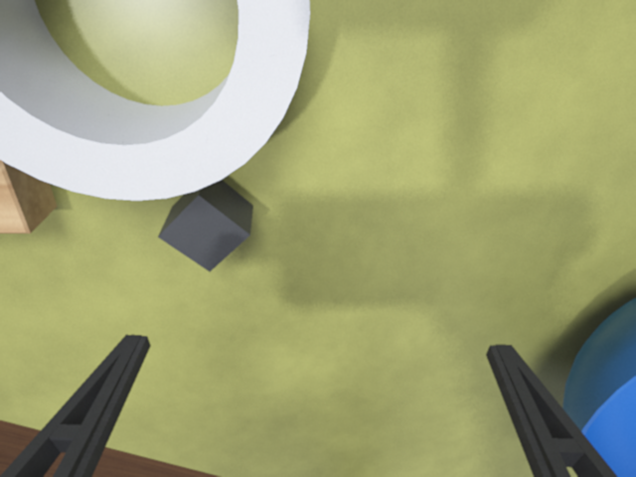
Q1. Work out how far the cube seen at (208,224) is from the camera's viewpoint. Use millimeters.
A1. Somewhere near 164 millimeters.

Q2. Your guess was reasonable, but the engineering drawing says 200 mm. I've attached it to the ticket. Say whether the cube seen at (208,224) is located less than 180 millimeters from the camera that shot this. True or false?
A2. False.

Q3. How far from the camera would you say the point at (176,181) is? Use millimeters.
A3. The camera is 160 millimeters from the point at (176,181).

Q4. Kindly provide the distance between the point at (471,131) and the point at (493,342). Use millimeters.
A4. 184 millimeters

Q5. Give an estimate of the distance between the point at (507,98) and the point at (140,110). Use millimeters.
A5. Straight line: 190 millimeters.

